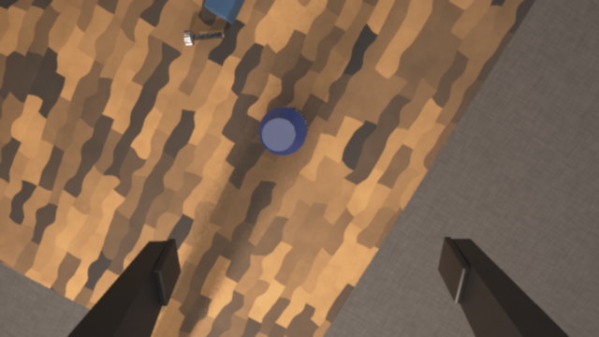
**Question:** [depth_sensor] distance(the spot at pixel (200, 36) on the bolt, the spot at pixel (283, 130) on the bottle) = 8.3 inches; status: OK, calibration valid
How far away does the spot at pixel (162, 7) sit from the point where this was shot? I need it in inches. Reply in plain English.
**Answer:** Seen from the camera, the spot at pixel (162, 7) lies at a depth of 18.7 inches.

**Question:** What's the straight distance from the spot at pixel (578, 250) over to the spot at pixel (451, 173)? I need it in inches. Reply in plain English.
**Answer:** The direct distance between the spot at pixel (578, 250) and the spot at pixel (451, 173) works out to 17.9 inches.

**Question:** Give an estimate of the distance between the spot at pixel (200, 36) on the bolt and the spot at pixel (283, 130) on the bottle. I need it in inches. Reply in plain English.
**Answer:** Going straight from the spot at pixel (200, 36) on the bolt to the spot at pixel (283, 130) on the bottle covers 8.3 inches.

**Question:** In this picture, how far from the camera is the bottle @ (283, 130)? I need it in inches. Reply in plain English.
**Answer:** Along the camera's viewing axis, the bottle @ (283, 130) is 13.4 inches out.

